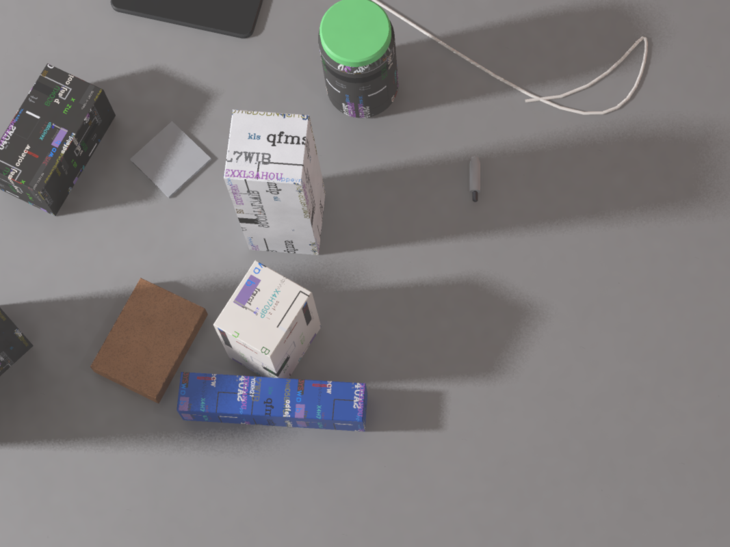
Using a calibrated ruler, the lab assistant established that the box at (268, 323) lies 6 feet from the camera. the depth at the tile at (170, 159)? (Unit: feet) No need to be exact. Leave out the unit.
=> 7
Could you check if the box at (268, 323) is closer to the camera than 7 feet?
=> Yes.
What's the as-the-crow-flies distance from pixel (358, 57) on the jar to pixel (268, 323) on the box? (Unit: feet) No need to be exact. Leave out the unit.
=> 1
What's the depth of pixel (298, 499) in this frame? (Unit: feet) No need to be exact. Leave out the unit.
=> 6
